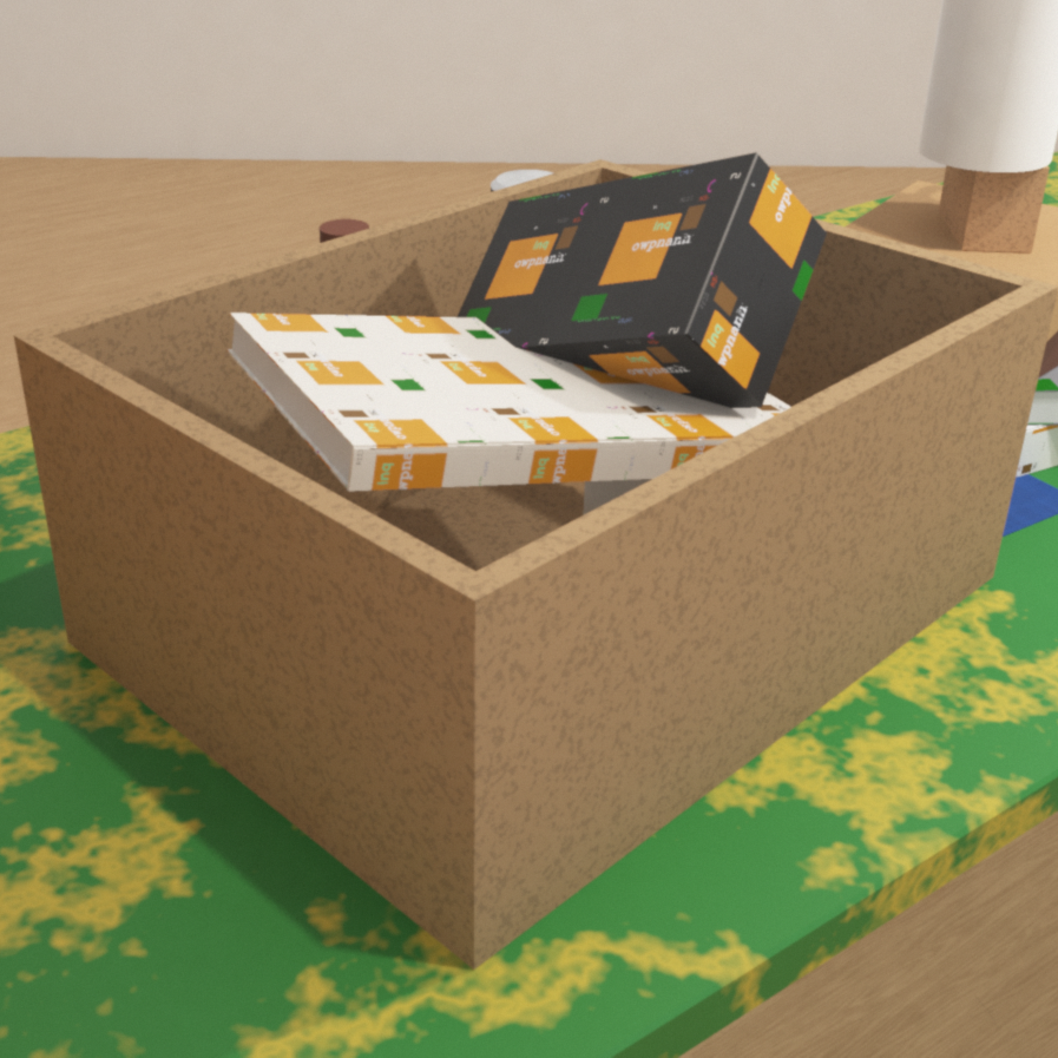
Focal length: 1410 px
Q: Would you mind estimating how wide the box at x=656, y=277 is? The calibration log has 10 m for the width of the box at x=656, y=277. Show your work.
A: 10 m can't be right, so I'll go by the picture.
Distance from the camera: about 66.7 cm
Opposite edges: (614, 374), (671, 169)
Size in the image = sqrt((671 - 614)^2 + (374 - 169)^2) = 213 px
Real size = distance from the camera * size in the image / focal length = 66.7 * 213 / 1410 = 10.1 cm
